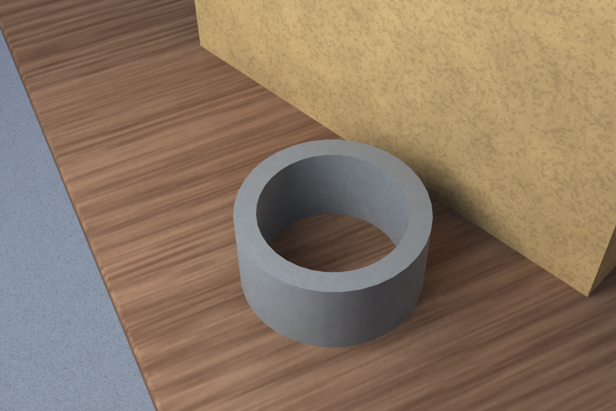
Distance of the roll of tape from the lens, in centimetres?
48.7

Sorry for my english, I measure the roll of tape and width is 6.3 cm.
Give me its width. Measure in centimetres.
6.3

